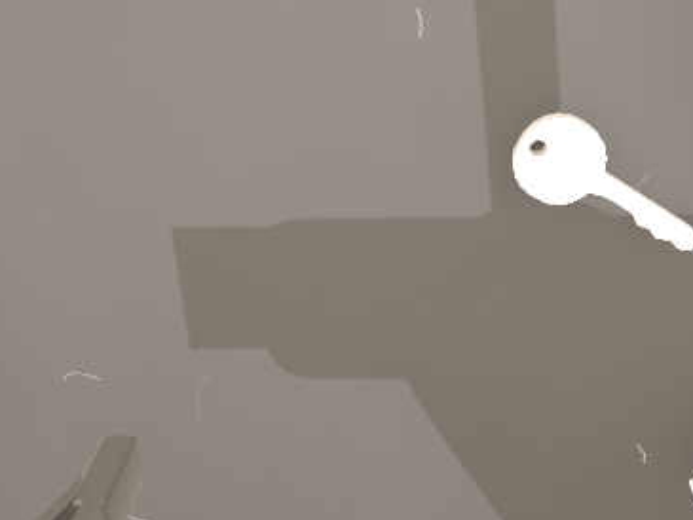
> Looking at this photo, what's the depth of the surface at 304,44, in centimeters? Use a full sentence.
The camera sees the surface at 304,44 at a depth of 20 cm.
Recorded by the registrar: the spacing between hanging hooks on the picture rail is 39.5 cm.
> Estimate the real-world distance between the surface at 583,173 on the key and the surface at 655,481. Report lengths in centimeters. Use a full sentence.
From the surface at 583,173 on the key to the surface at 655,481 it is 9.9 cm.
